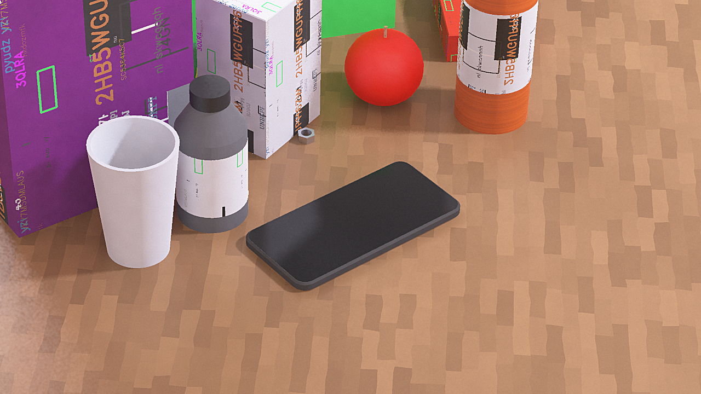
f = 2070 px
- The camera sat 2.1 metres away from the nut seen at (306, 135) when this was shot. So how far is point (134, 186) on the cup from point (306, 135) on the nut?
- 0.28 metres
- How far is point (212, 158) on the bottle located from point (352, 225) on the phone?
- 0.16 metres
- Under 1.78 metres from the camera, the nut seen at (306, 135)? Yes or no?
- no
